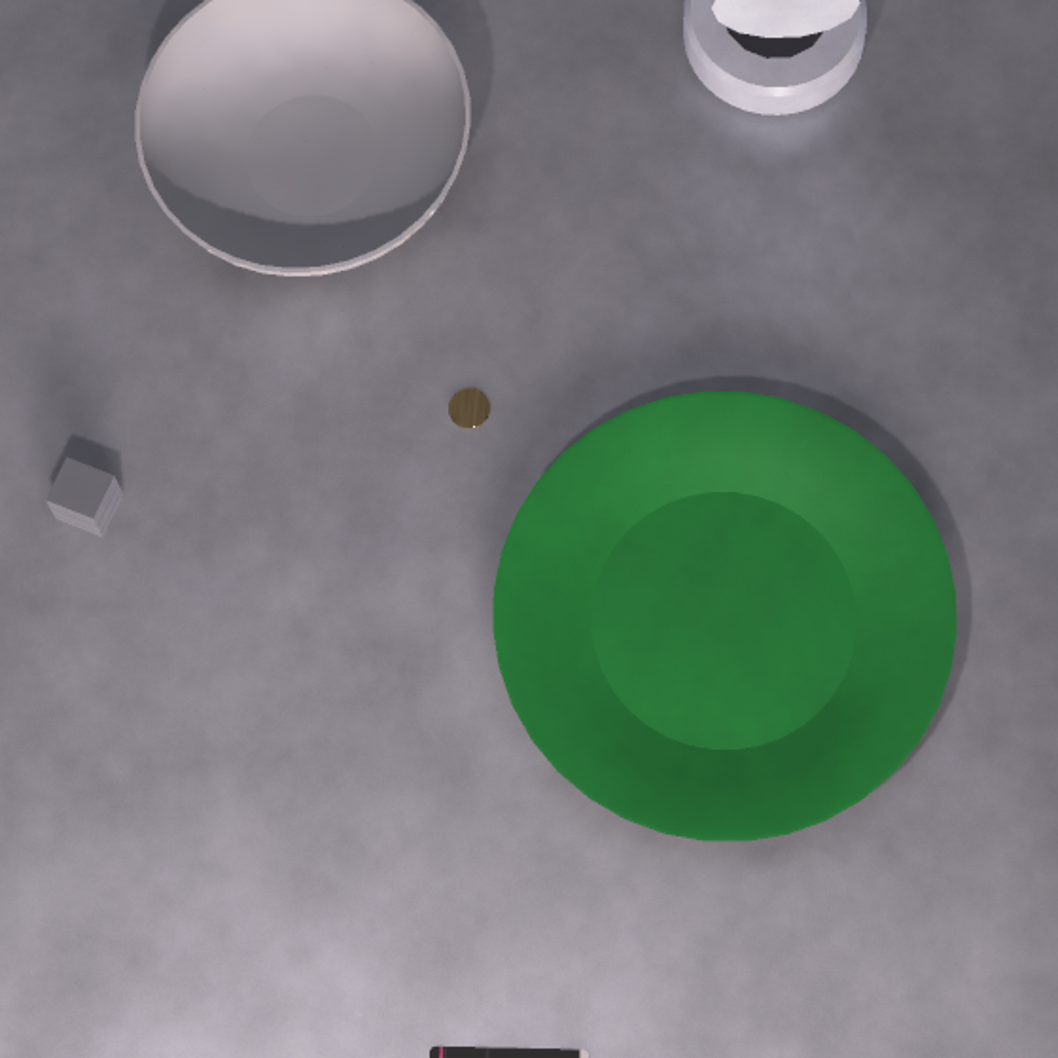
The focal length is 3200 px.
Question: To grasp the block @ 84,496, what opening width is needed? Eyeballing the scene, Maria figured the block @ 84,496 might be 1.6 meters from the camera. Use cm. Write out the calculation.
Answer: Distance ≈ 182.8 cm
Opposite edges: (53, 484), (115, 509)
Size in the image = √((115 − 53)² + (509 − 484)²) = 67 px
True size = distance × size in the image ÷ focal length = 182.8 × 67 ÷ 3200 = 3.8 cm
